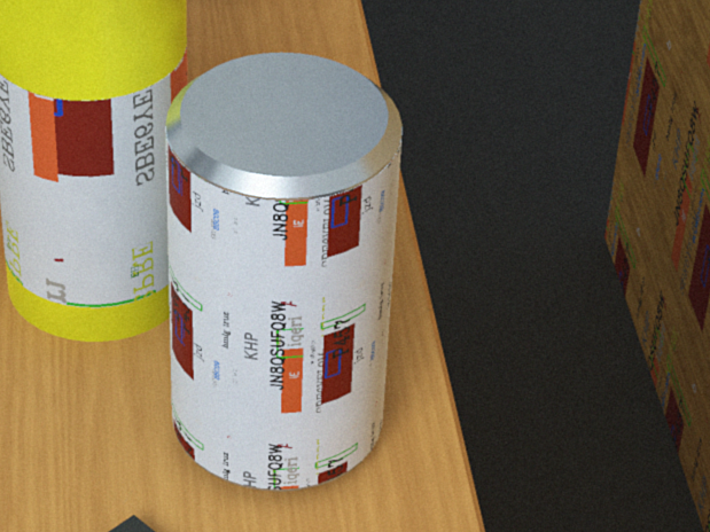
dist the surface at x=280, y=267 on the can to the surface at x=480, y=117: 142.5 cm
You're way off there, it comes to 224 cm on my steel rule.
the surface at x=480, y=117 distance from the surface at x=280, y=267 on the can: 224 cm
